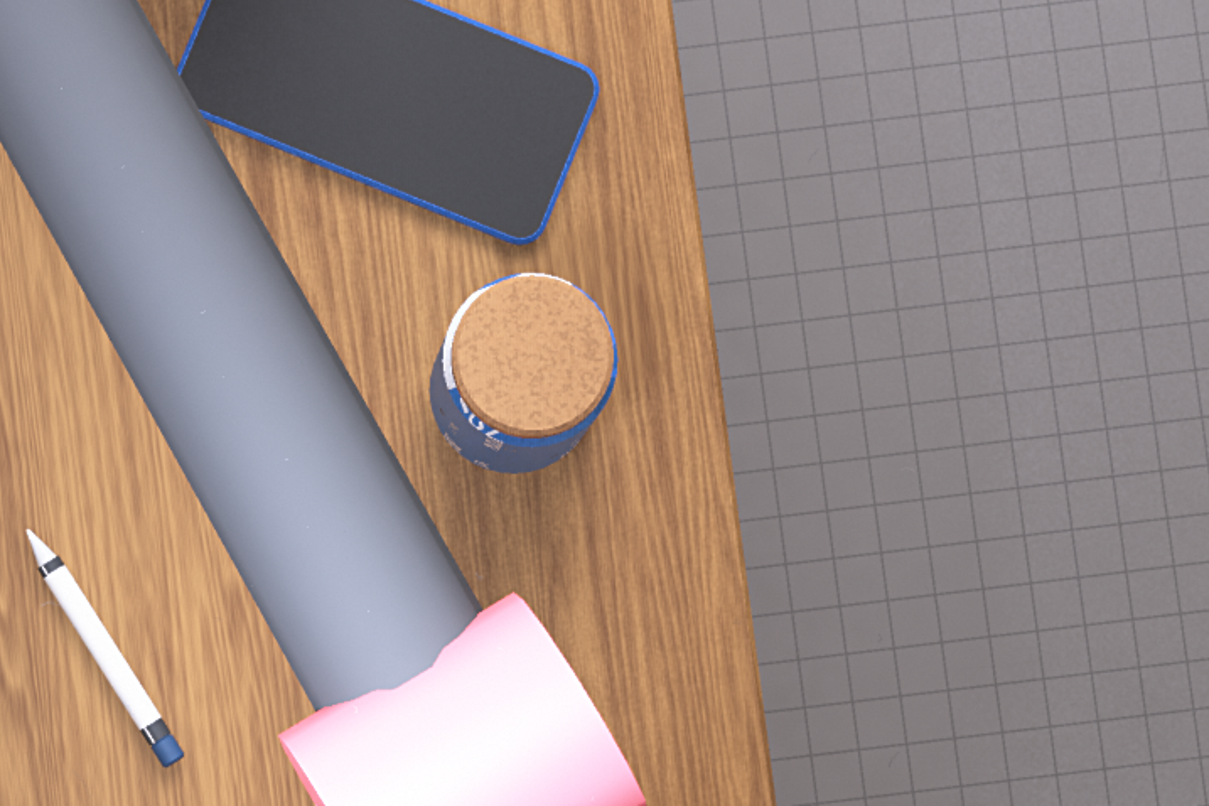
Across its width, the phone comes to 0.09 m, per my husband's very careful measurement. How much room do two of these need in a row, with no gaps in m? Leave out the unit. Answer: 0.18
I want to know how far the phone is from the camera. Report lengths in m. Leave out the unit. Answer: 3.5
